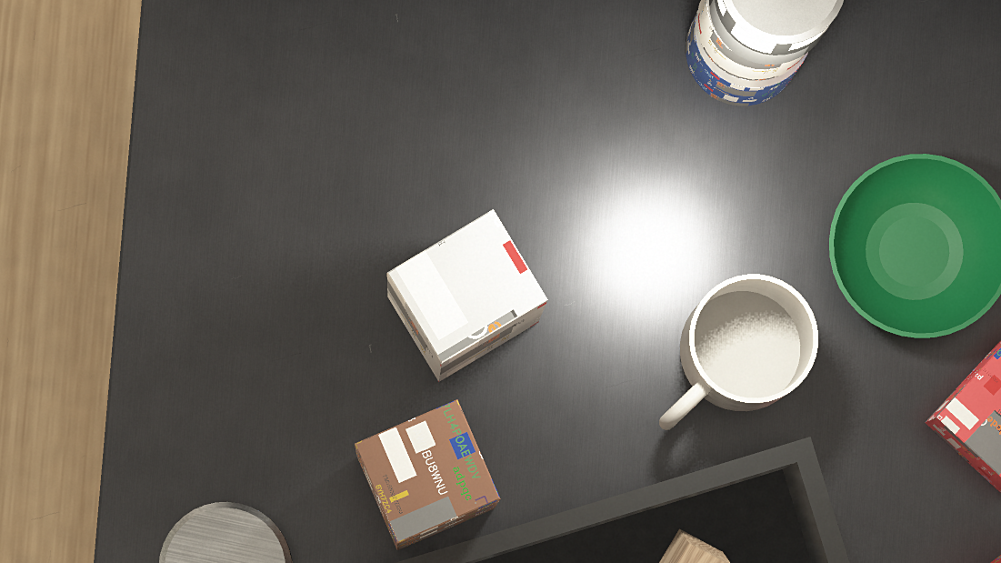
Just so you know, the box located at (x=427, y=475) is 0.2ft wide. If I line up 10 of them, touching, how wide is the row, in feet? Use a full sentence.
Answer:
Going by the figure you gave, it's 2ft.
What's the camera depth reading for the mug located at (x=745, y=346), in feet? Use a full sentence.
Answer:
The depth of the mug located at (x=745, y=346) is 9.2ft.
